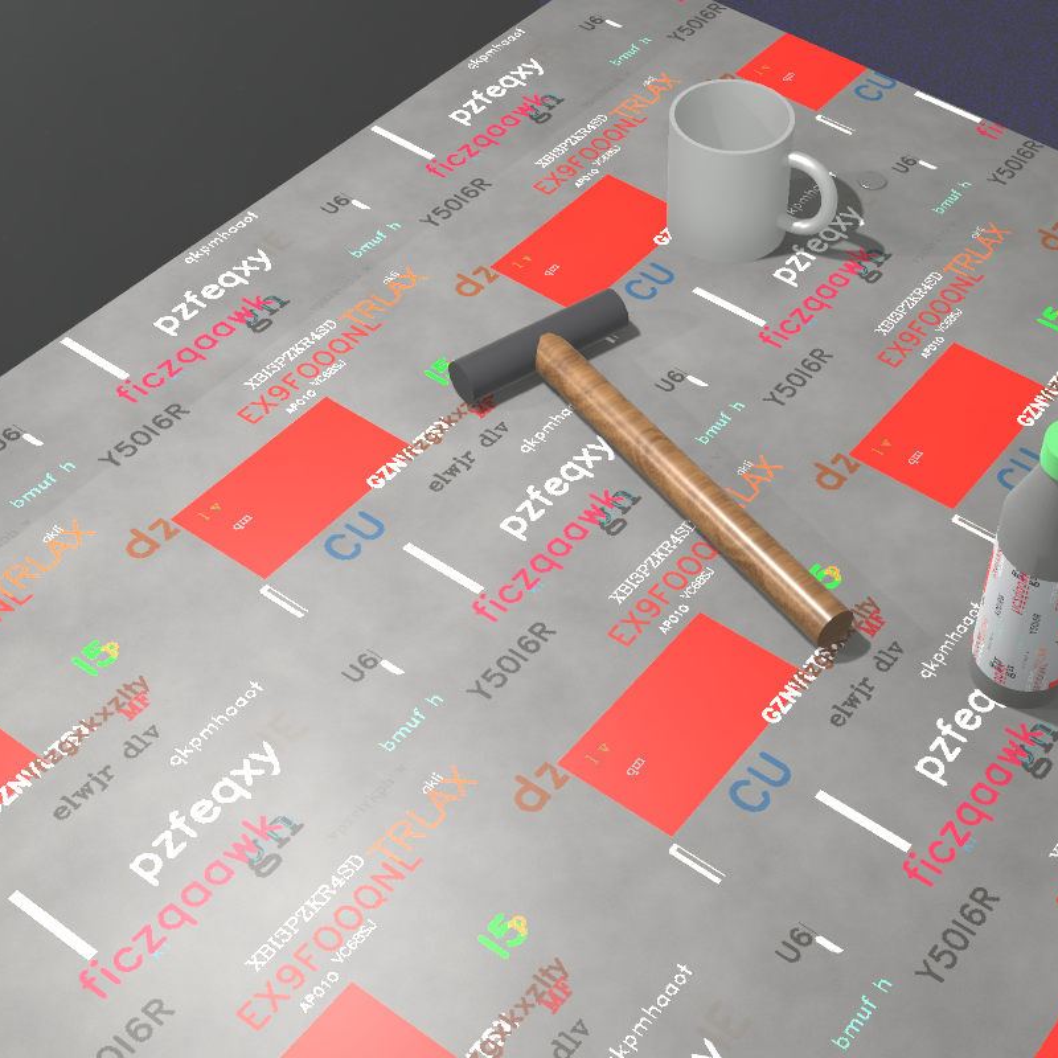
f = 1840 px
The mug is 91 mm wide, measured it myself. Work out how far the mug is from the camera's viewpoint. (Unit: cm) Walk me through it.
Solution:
Real size: about 9.1 cm (given)
Endpoints: (668, 171), (827, 171)
Apparent size = 827 - 668 = 159 px
Depth = focal length * real size / apparent size = 1840 * 9.1 / 159 = 105.3 cm
